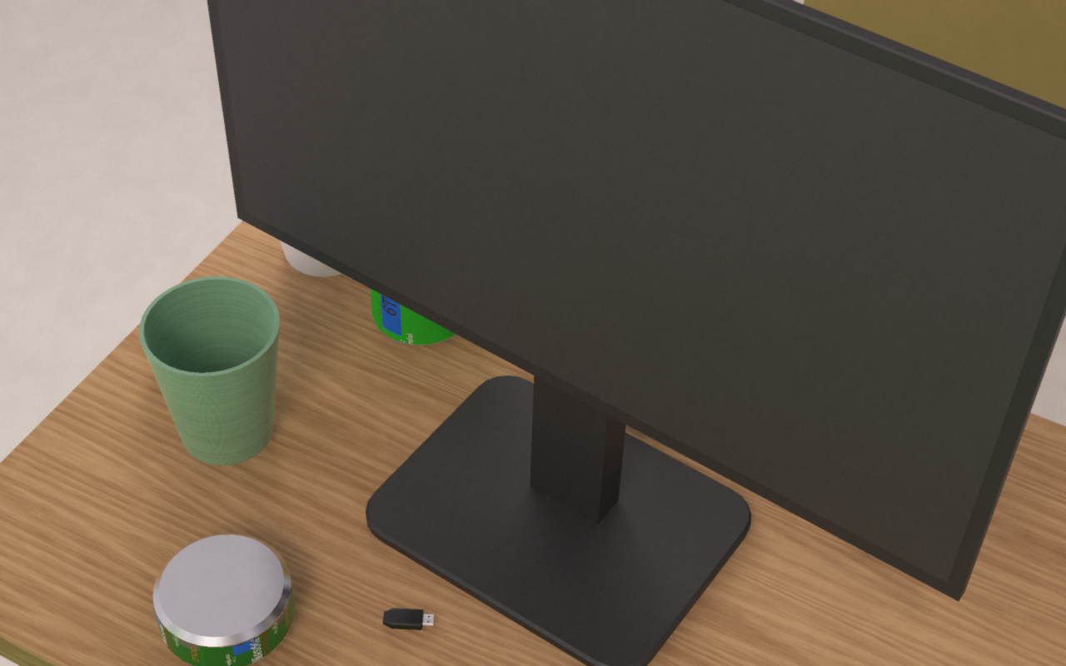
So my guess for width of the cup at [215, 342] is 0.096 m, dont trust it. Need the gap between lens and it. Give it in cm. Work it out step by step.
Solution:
Actual size ≈ 7.9 cm
Opposite edges: (152, 370), (276, 370)
Size in the image = 276 - 152 = 124 px
Focal length ≈ 1670 px
Depth = focal length · actual size / size in the image = 1670 · 7.9 / 124 = 106.4 cm
